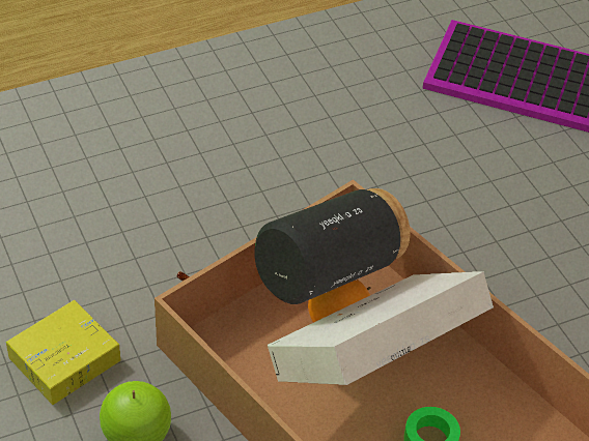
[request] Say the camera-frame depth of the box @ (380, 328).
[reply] That's 45.7 inches.
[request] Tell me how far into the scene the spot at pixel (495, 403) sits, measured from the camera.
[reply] It's 50.2 inches away.
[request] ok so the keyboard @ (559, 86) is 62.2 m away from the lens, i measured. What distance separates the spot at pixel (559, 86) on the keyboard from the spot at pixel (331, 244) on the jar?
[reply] It's about 19.7 inches.
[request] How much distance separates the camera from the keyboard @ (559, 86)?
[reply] About 62.2 inches, going by the photo. Is 62.2 m a typo?
